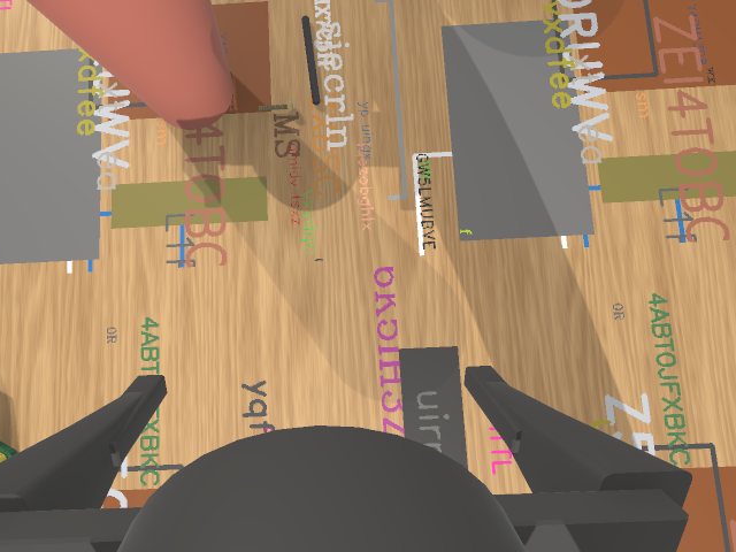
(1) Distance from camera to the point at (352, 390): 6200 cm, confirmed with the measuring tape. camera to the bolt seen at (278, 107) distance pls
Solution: ~20.5 cm.
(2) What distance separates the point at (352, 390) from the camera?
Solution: That 6200 cm doesn't fit this picture. I'd estimate 19.8 cm.
